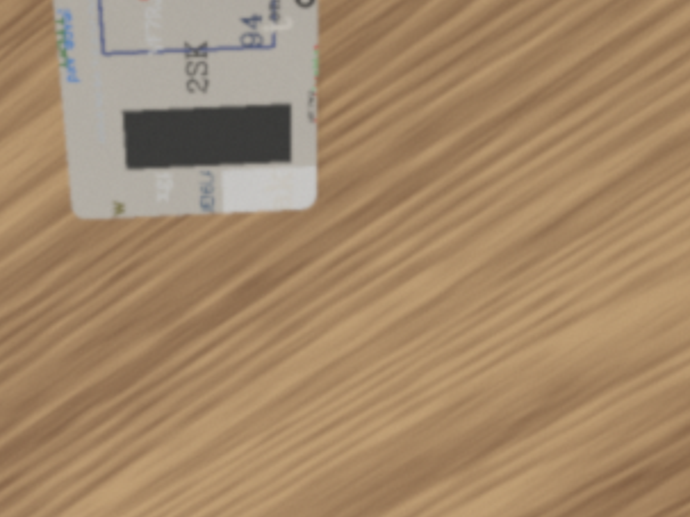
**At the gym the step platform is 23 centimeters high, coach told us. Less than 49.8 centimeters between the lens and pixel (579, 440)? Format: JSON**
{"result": true}

